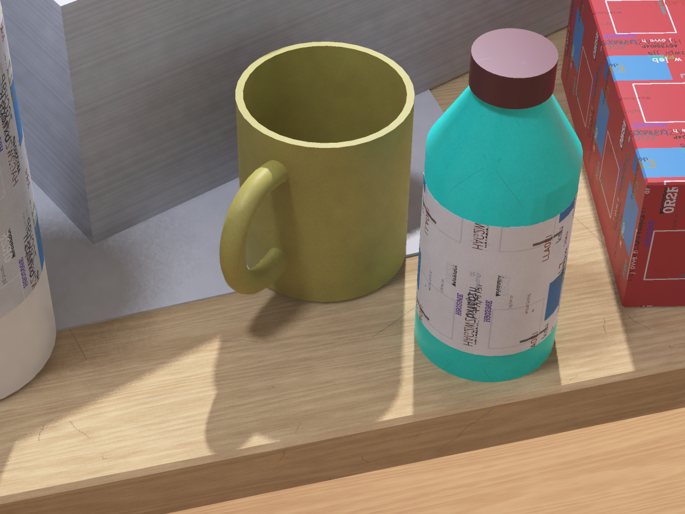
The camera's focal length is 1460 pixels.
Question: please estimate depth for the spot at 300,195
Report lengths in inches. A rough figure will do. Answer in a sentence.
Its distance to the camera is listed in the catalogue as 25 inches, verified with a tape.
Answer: Along the camera's viewing axis, the spot at 300,195 is 25 inches out.

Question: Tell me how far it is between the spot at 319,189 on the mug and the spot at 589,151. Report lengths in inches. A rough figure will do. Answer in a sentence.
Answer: A straight line from the spot at 319,189 on the mug to the spot at 589,151 would be 7 inches long.

